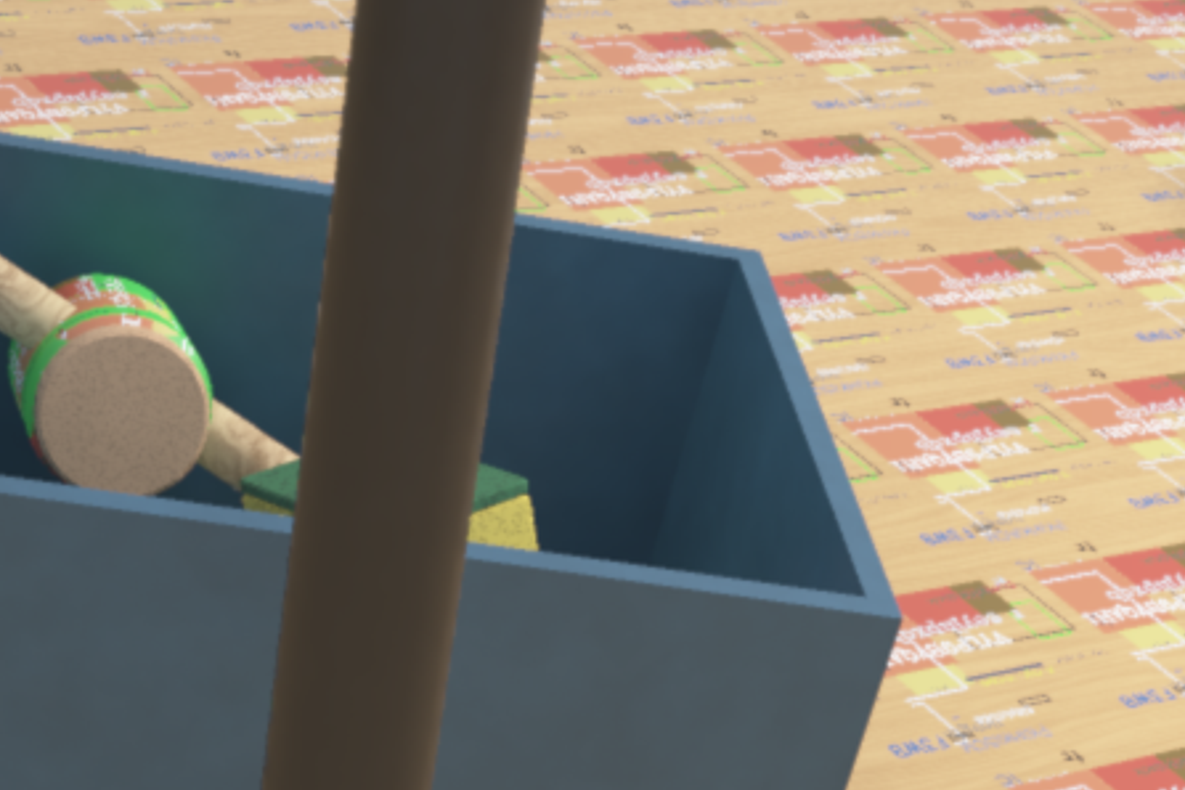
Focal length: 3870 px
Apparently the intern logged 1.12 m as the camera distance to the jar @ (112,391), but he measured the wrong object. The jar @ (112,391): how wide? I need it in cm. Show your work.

Distance from the camera ~ 153.1 cm
Edge pixels: (30, 435), (187, 341)
Size in pixels = sqrt((187 - 30)**2 + (435 - 341)**2) = 183 px
True size = distance from the camera * size in pixels / focal length = 153.1 * 183 / 3870 = 7.2 cm
